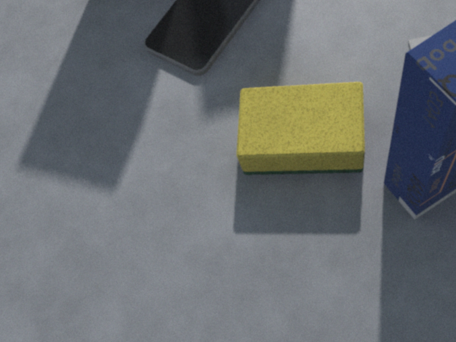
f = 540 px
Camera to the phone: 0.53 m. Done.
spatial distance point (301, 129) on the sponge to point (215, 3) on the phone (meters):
0.182
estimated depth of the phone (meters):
0.53
